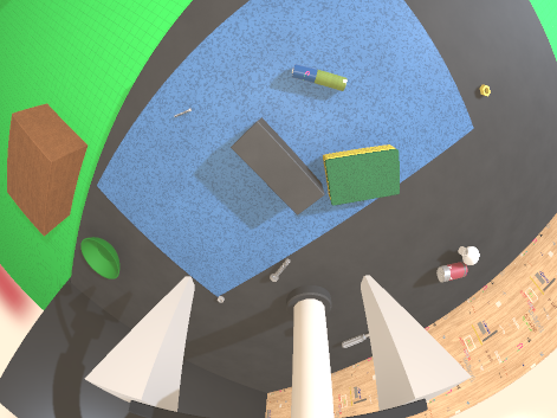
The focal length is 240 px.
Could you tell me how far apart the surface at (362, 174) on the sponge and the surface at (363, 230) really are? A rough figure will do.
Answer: Approx. 11 centimetres.
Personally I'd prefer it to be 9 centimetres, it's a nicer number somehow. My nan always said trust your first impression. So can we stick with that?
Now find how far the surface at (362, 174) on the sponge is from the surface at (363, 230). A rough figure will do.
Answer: Approx. 11 centimetres.
